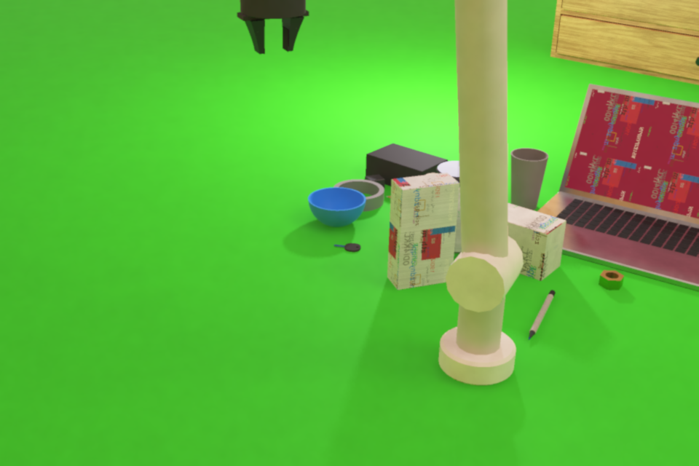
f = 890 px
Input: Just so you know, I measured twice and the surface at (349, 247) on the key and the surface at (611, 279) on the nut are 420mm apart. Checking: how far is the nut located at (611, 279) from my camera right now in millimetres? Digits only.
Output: 1364
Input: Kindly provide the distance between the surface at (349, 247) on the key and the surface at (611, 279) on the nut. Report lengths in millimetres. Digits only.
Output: 420
